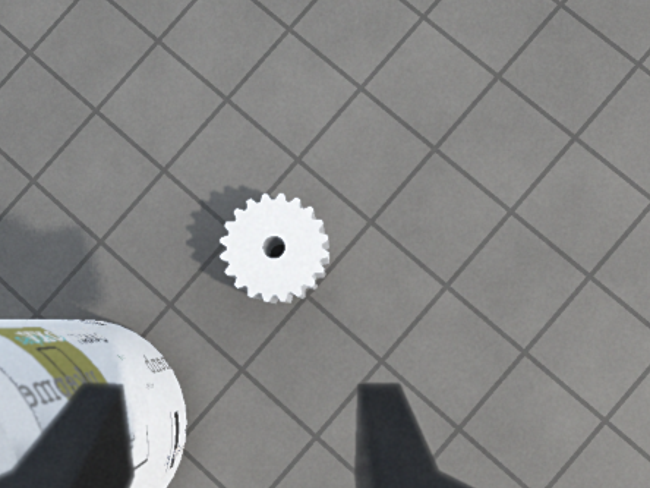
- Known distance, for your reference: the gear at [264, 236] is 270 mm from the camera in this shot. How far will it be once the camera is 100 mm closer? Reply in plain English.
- That would be 170 mm.
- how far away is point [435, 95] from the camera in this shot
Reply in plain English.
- 308 mm from the camera.
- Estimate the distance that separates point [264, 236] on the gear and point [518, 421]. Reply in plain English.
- 145 mm
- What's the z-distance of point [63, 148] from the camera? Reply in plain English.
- Depth: 309 mm.
